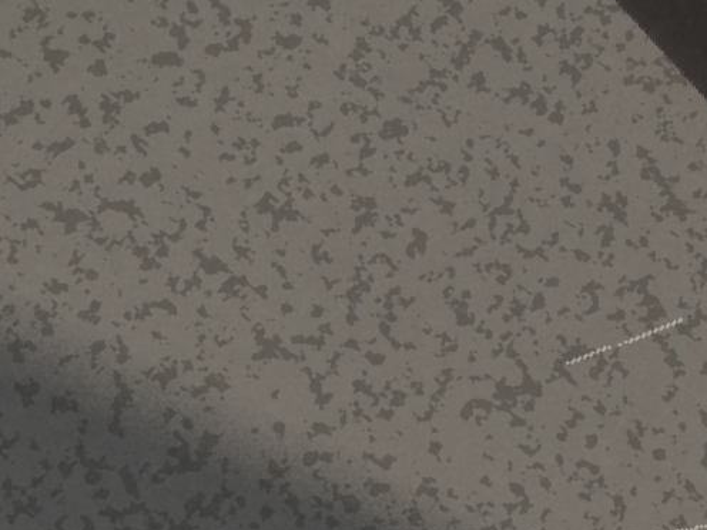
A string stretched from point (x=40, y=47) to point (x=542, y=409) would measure 10.7 cm.
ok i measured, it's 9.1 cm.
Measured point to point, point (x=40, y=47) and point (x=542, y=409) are 9.1 cm apart.
